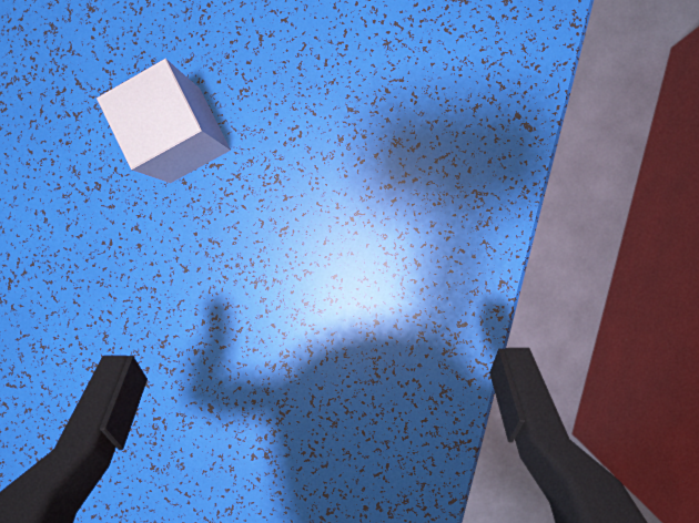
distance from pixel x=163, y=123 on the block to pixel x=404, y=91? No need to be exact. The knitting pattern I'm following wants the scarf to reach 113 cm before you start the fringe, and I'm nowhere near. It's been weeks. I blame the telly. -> 10 cm
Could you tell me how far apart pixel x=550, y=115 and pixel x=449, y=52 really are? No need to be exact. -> 5 cm
